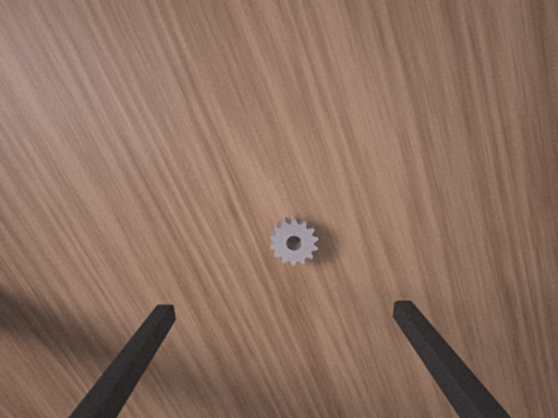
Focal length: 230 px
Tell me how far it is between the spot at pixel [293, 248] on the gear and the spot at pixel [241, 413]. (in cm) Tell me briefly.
Straight line: 19.9 centimeters.
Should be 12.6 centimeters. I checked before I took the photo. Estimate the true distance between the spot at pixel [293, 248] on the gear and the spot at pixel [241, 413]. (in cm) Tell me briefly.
12.6 centimeters
